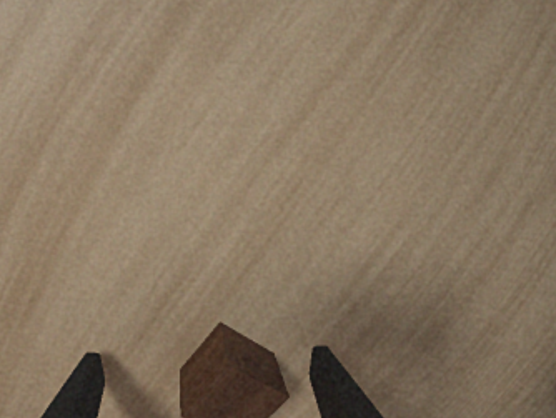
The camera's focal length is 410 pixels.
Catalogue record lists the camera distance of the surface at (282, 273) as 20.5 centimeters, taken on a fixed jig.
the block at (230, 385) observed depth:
17.3 centimeters
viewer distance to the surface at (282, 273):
20.5 centimeters
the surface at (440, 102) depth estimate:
20 centimeters
